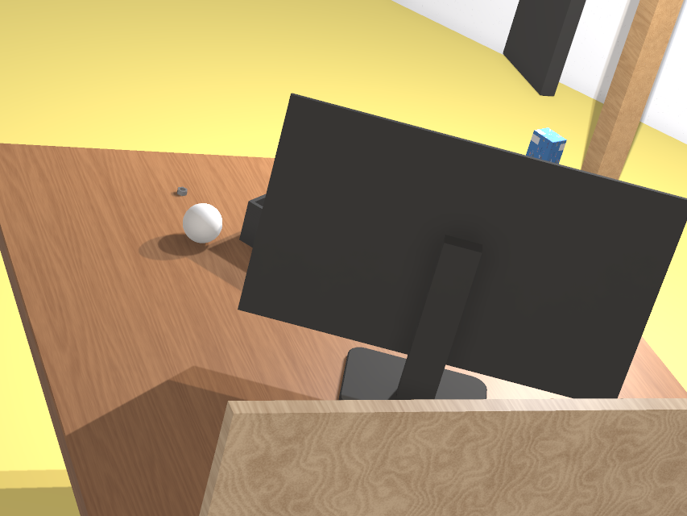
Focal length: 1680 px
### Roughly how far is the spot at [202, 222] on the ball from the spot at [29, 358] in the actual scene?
The direct distance between the spot at [202, 222] on the ball and the spot at [29, 358] works out to 0.9 meters.

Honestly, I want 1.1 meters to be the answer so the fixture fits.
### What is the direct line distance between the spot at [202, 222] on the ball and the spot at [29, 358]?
Measured point to point, the spot at [202, 222] on the ball and the spot at [29, 358] are 0.9 meters apart.

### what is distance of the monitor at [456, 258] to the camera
Relative to the camera, the monitor at [456, 258] sits at a depth of 2.4 meters.

